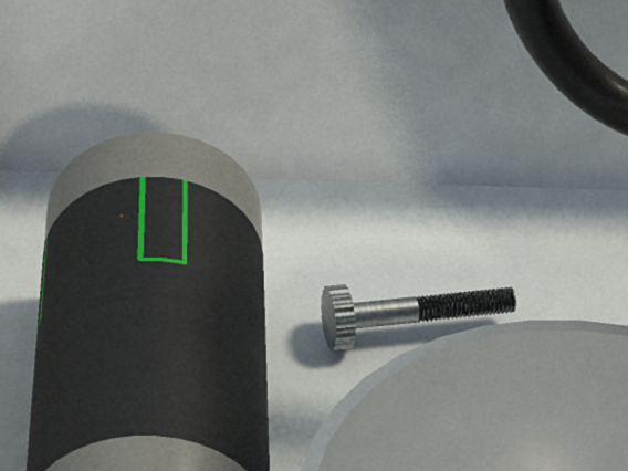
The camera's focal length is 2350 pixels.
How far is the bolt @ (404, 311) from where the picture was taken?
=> 20.5 in.
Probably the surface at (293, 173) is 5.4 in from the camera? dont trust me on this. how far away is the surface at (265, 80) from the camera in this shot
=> 21.5 in.
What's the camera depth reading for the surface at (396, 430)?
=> 18.2 in.
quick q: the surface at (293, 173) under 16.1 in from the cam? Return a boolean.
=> False
